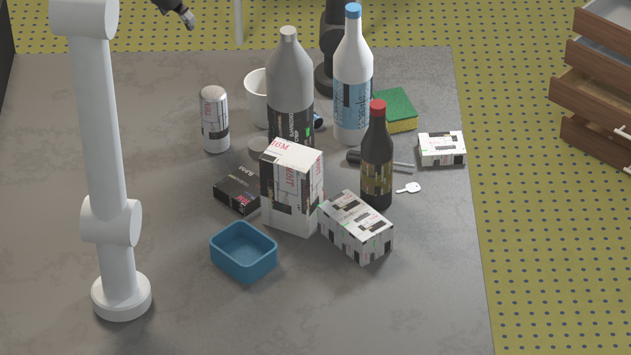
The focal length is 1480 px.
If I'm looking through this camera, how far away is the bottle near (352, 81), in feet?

approx. 9.2ft

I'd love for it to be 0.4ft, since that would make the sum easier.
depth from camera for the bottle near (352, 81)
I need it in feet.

approx. 9.2ft

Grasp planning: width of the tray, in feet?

approx. 0.4ft

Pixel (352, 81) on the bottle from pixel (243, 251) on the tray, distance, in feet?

approx. 1.3ft

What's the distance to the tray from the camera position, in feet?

approx. 8.8ft

